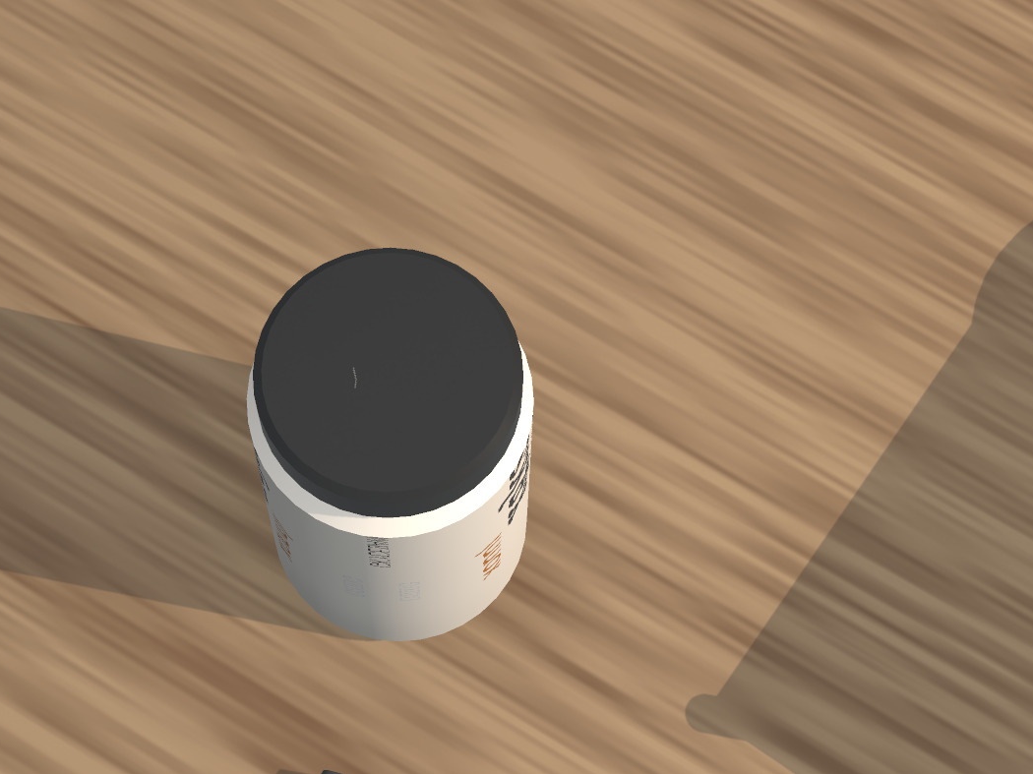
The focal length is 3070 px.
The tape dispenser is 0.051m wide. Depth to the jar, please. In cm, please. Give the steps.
Real size ≈ 6.2 cm
Opposite edges: (251, 436), (530, 452)
Size in the image = √((530 - 251)² + (452 - 436)²) = 279 px
Depth = focal length · real size / size in the image = 3070 · 6.2 / 279 = 68.2 cm
